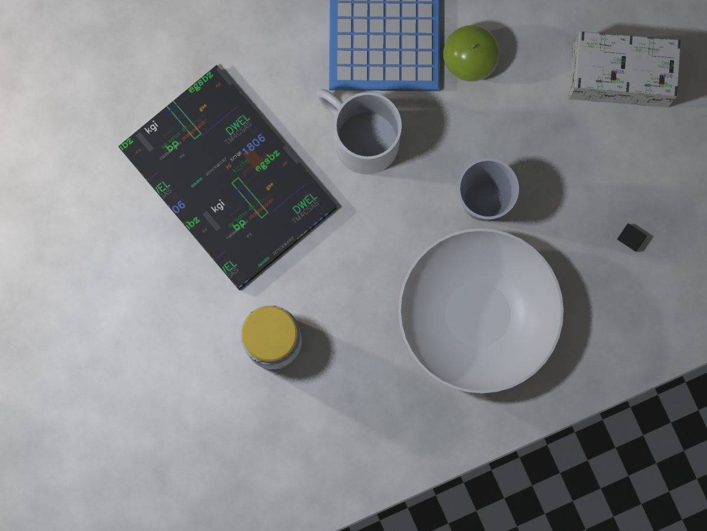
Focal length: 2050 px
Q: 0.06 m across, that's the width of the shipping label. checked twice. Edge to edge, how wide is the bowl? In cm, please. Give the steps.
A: Distance from the camera ≈ 234.3 cm
Edges: (401, 290), (560, 330)
Apparent size = √((560 − 401)² + (330 − 290)²) = 164 px
Real size = distance from the camera × apparent size ÷ focal length = 234.3 × 164 ÷ 2050 = 18.7 cm
